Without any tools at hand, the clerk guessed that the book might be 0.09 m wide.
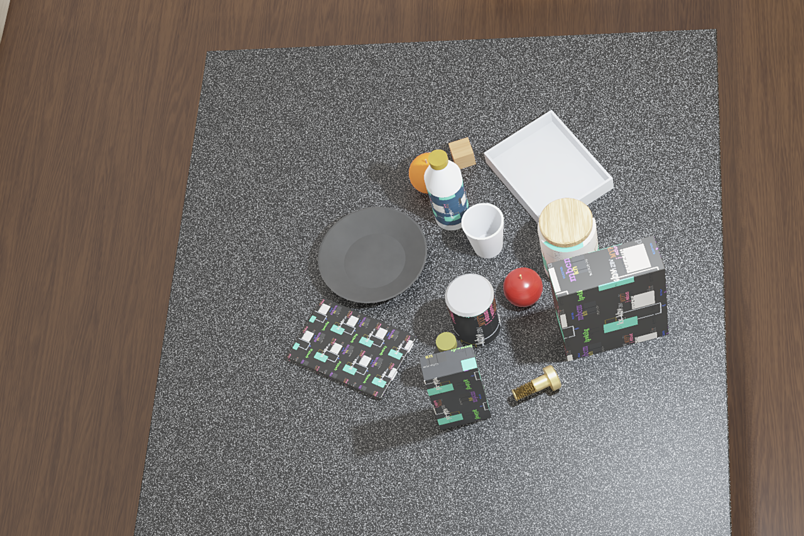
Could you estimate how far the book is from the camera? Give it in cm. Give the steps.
Physical size ≈ 11.8 cm
Edge pixels: (337, 381), (366, 315)
Size in the image = √((366 - 337)² + (381 - 315)²) = 72 px
Focal length ≈ 1680 px
Distance from the camera = focal length × physical size / size in the image = 1680 × 11.8 / 72 = 275.3 cm
